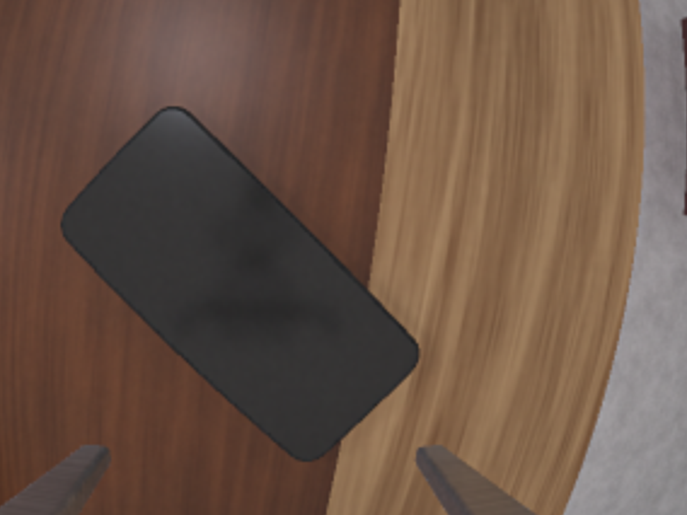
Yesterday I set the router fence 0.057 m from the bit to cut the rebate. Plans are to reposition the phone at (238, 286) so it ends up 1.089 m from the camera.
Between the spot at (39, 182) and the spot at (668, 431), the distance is 1.444 m.
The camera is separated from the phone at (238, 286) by 0.185 m.
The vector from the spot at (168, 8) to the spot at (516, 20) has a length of 0.169 m.
